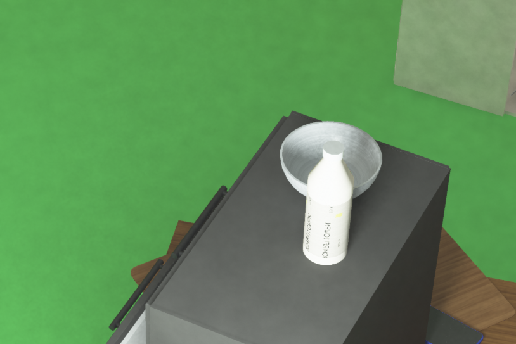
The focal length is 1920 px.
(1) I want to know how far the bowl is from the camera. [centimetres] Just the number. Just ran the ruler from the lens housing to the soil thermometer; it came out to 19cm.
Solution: 294
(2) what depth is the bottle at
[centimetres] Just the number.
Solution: 272
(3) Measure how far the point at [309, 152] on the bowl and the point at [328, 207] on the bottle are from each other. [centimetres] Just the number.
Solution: 24
